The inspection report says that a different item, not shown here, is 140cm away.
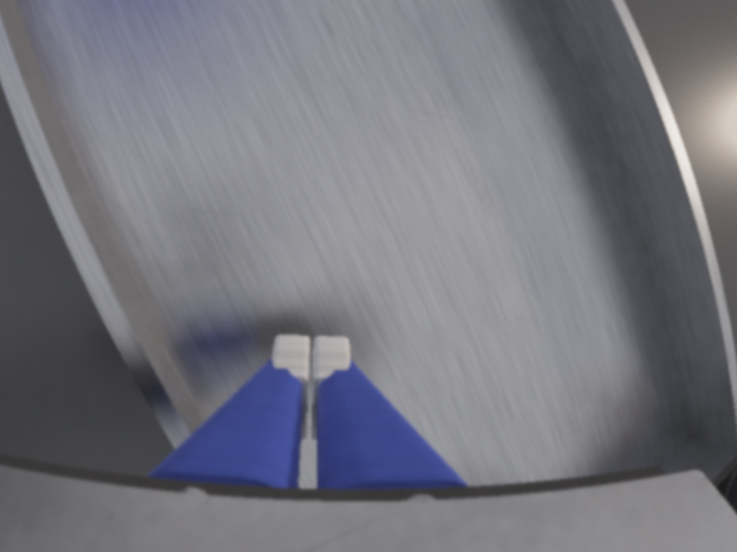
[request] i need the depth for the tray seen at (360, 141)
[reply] Around 16.6cm.
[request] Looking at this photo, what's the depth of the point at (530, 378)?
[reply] Around 19cm.
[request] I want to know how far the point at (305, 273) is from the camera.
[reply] Around 16.4cm.
